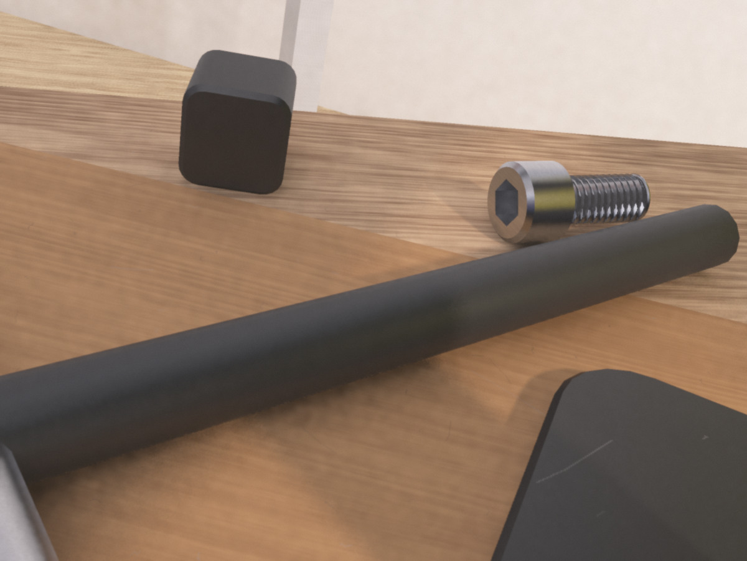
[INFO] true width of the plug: 3.9 cm.
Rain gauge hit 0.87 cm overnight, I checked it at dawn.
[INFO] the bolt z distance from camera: 30.9 cm.
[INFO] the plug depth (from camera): 30.1 cm.
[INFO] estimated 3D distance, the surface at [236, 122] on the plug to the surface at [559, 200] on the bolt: 12.1 cm.
